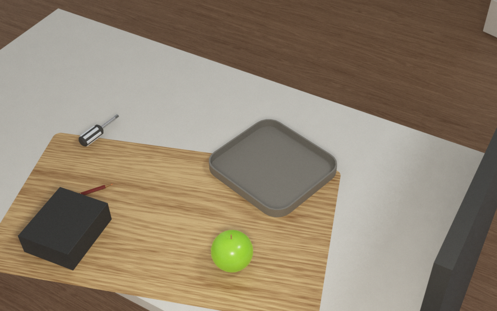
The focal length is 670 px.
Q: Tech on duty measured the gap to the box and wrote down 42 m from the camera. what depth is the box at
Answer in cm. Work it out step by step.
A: 42 m can't be right, so I'll go by the picture.
True size ≈ 11.7 cm
Edges: (41, 208), (91, 246)
Apparent size = sqrt((91 - 41)^2 + (246 - 208)^2) = 63 px
Distance = focal length * true size / apparent size = 670 * 11.7 / 63 = 124.4 cm
